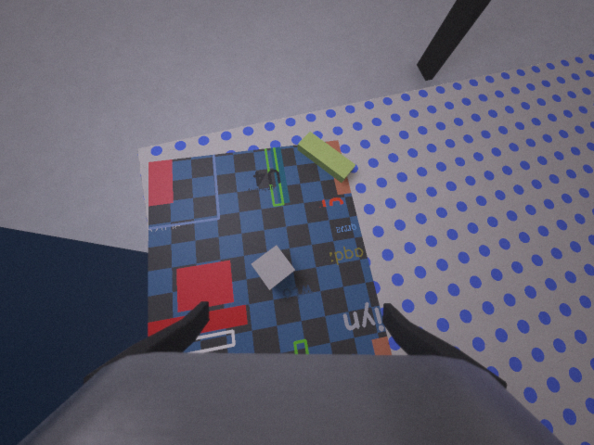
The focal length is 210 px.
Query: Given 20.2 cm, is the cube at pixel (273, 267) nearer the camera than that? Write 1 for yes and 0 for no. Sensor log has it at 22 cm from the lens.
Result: 0
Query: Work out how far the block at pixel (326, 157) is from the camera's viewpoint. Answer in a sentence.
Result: The block at pixel (326, 157) is at a depth of 27.9 cm.
